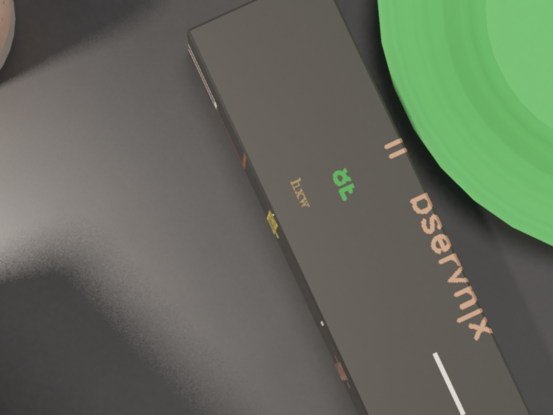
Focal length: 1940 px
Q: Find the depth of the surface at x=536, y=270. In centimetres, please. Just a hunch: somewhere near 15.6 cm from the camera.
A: The camera sees the surface at x=536, y=270 at a depth of 63.6 cm.
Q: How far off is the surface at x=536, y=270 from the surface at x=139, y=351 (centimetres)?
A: The Euclidean distance from the surface at x=139, y=351 to the surface at x=536, y=270 measures 13.3 cm.
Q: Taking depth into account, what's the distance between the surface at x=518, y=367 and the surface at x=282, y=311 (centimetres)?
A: Straight-line distance, the surface at x=518, y=367 to the surface at x=282, y=311: 7.9 cm.
